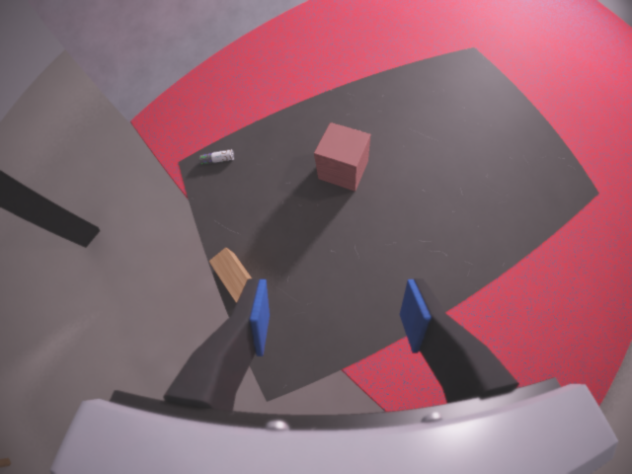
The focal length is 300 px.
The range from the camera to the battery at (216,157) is 39.5 cm.
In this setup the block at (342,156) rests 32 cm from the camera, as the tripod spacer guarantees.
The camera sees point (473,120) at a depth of 39.1 cm.
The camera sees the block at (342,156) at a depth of 32 cm.
